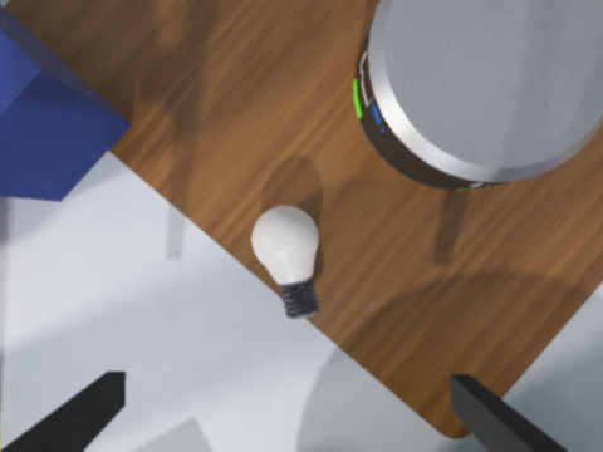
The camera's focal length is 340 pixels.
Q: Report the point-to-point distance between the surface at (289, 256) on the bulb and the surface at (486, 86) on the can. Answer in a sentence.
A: The 3D distance between the surface at (289, 256) on the bulb and the surface at (486, 86) on the can comes to 3 in.
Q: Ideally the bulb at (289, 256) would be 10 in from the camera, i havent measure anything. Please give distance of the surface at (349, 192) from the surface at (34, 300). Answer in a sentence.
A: Measured point to point, the surface at (349, 192) and the surface at (34, 300) are 6 in apart.
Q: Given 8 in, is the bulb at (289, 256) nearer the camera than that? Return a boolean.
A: True
